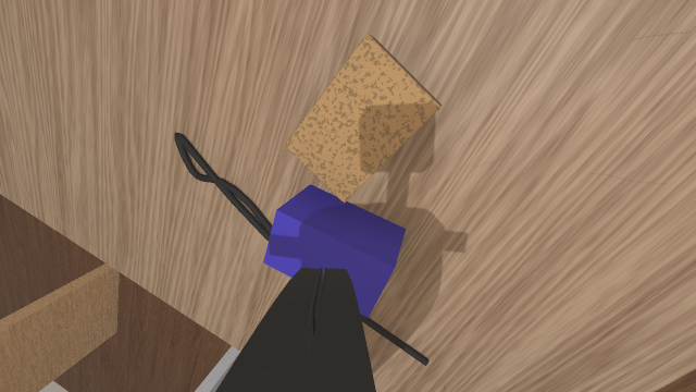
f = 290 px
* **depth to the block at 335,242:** 182mm
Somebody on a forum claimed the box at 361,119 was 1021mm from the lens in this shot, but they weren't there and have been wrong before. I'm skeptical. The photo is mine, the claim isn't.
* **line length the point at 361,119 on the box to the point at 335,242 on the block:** 79mm
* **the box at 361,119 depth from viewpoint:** 181mm
